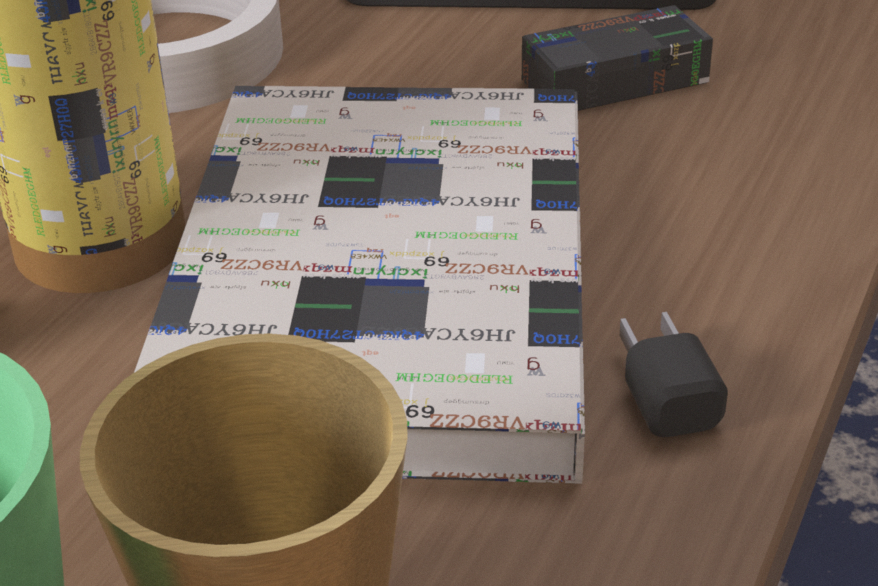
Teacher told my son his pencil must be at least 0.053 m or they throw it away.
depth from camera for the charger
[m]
approximately 0.4 m
